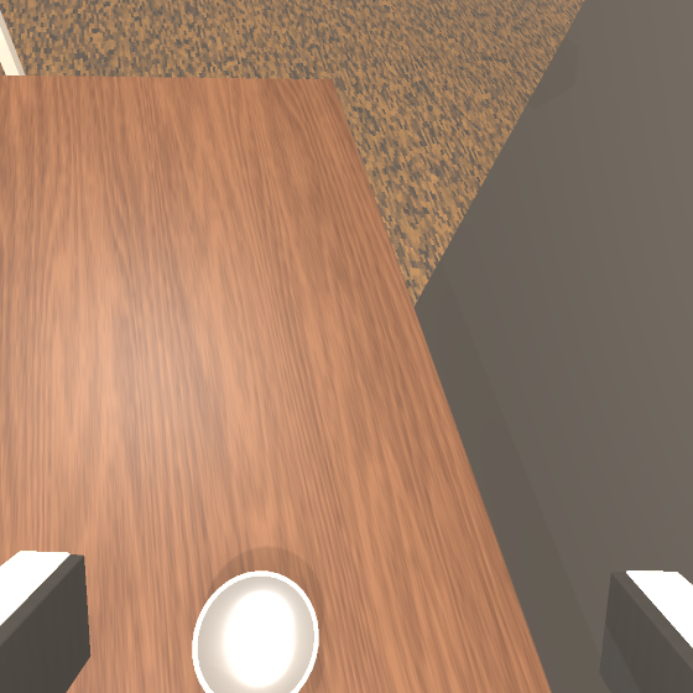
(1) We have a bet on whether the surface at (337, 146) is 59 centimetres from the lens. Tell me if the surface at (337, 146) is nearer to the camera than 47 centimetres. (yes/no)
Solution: no
